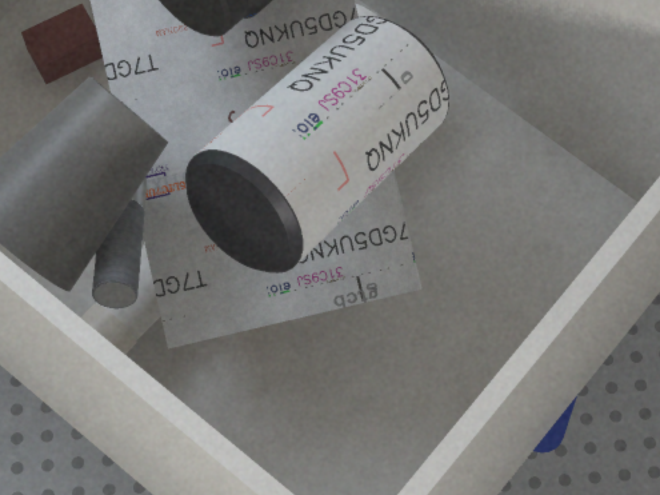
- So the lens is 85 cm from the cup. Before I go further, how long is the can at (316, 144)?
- Roughly 14 cm
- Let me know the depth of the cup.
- 85 cm
